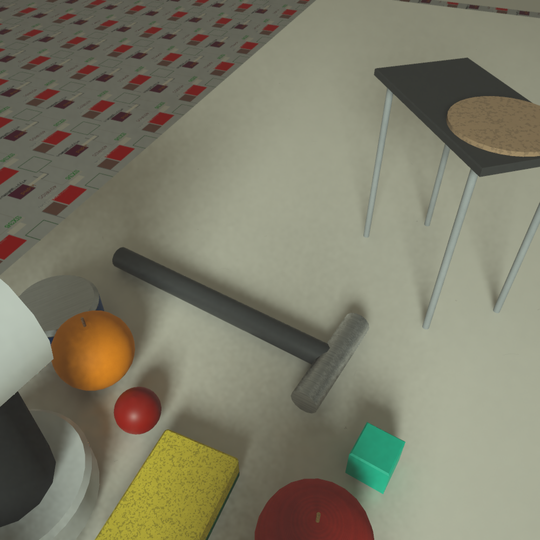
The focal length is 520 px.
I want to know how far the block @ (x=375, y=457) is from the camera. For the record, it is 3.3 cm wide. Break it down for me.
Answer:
Real size ≈ 3.3 cm, as given
Edge pixels: (353, 446), (394, 468)
Apparent size = √((394 - 353)² + (468 - 446)²) = 47 px
Depth = focal length × real size / apparent size = 520 × 3.3 / 47 = 36.5 cm
